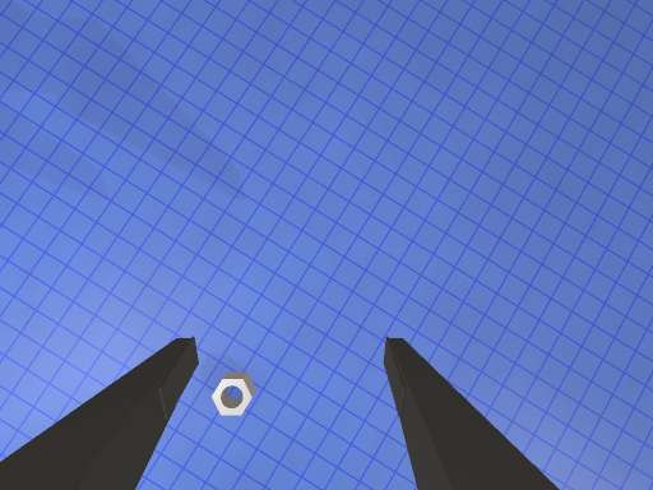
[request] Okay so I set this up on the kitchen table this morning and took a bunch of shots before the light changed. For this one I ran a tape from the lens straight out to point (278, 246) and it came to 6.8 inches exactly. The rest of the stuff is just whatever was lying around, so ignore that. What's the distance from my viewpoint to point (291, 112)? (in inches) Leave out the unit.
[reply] 7
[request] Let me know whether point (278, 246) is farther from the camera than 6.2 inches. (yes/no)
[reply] yes
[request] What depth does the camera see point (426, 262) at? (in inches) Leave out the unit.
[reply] 6.9
